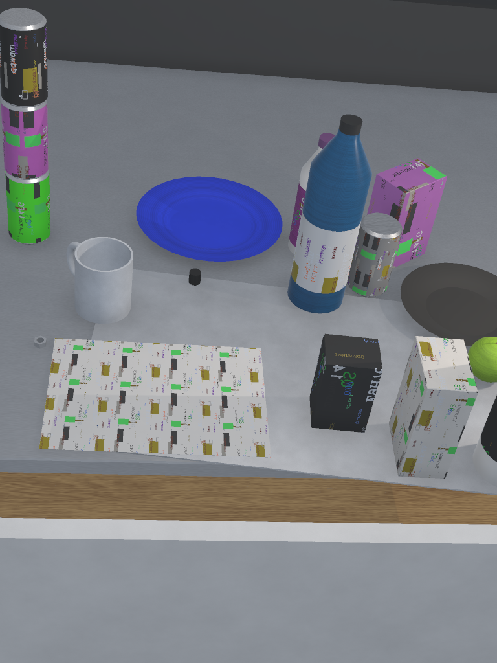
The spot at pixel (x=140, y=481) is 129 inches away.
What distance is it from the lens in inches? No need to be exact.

129 inches.

